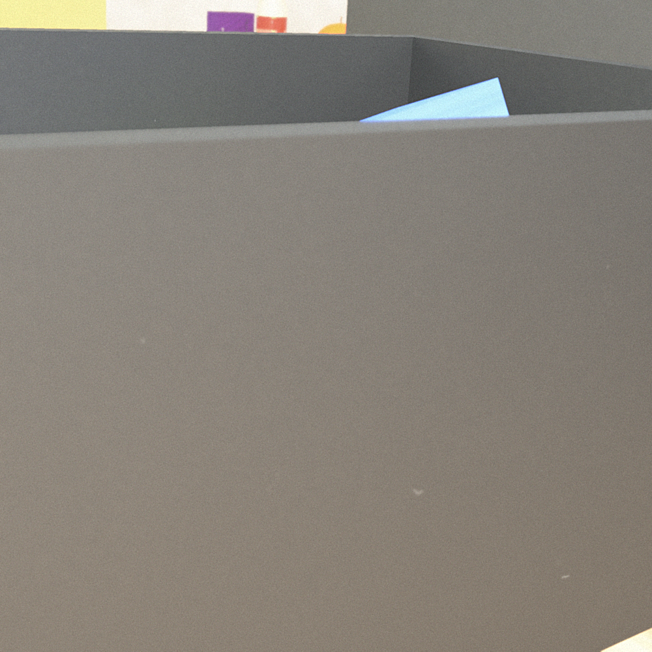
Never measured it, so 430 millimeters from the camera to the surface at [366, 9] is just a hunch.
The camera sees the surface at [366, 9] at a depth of 720 millimeters.
